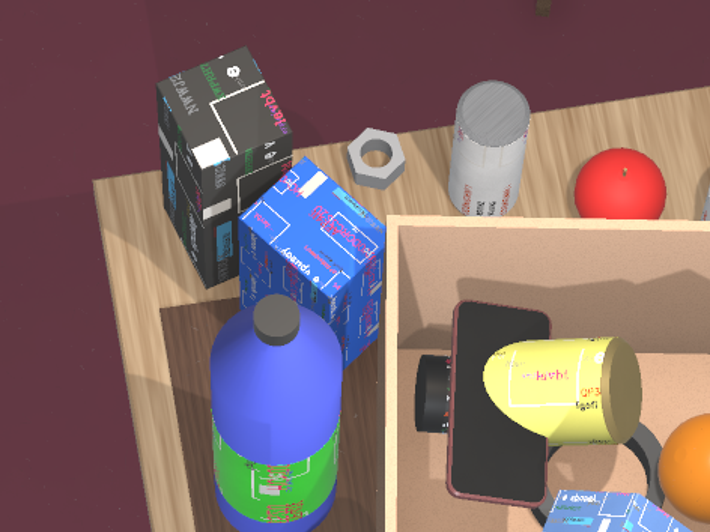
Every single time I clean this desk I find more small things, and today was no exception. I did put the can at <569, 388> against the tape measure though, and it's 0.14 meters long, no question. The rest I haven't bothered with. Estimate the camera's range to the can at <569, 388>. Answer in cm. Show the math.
Actual span ≈ 14.0 cm (from the question)
Edges: (490, 394), (642, 389)
Span in pixels = √((642 − 490)² + (394 − 389)²) = 152 px
Focal length ≈ 3540 px
Depth = focal length × actual span ÷ span in pixels = 3540 × 14.0 ÷ 152 = 326.1 cm
